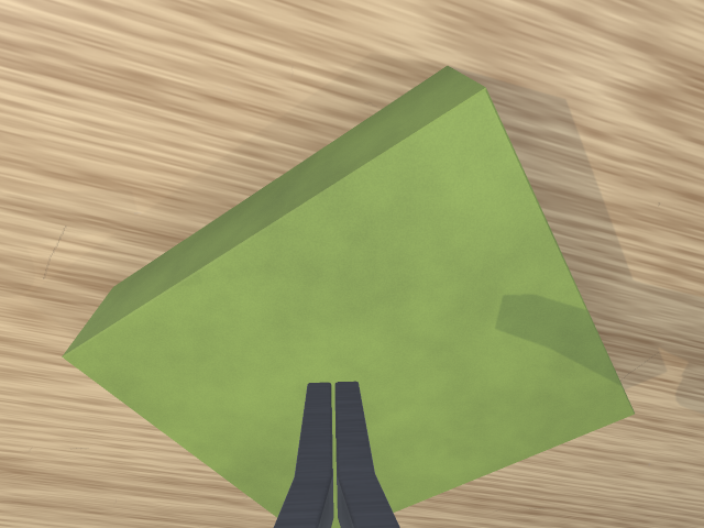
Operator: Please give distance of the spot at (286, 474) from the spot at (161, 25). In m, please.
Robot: 0.249m
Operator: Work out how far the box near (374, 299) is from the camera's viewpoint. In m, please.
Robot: 0.21m
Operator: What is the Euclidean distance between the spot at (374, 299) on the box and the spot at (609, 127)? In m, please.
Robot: 0.156m
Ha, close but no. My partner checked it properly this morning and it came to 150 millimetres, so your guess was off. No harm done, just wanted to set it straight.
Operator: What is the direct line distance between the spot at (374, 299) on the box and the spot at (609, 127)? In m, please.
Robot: 0.15m
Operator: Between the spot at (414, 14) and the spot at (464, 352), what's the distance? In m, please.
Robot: 0.157m
